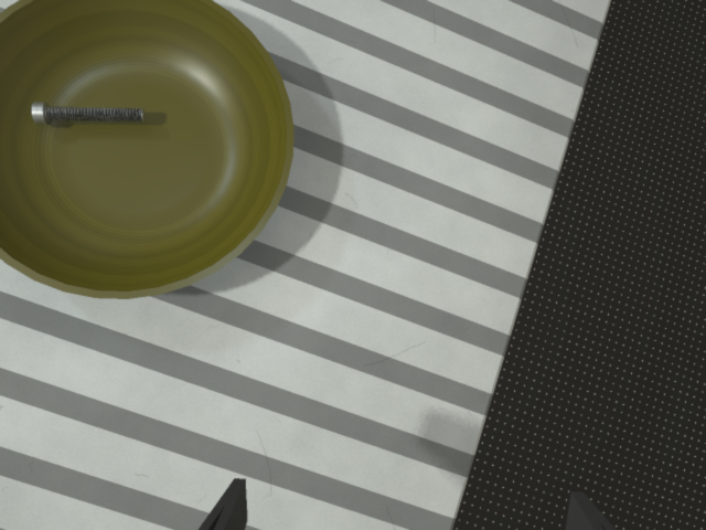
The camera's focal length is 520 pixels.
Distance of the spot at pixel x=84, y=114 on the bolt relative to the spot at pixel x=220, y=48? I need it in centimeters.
Close to 6.4cm.

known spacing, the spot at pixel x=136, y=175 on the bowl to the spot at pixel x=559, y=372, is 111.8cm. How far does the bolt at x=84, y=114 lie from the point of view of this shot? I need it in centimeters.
That's 22cm.

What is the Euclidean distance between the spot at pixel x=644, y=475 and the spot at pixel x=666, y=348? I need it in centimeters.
29cm

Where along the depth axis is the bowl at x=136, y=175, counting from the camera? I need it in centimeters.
22.9cm from the camera.

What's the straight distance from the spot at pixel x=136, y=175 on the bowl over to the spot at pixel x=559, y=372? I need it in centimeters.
111.8cm, going by the figure you gave.

